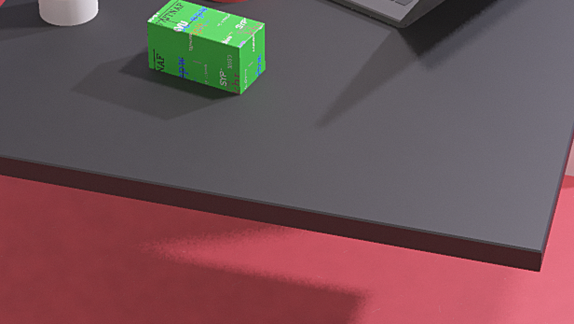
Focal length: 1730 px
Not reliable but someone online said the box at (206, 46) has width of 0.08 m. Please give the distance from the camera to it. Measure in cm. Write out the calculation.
Actual span ≈ 8.8 cm
Endpoints: (196, 80), (215, 11)
Span in pixels = √((215 − 196)² + (80 − 11)²) = 72 px
Distance from the camera = focal length × actual span ÷ span in pixels = 1730 × 8.8 ÷ 72 = 211.4 cm
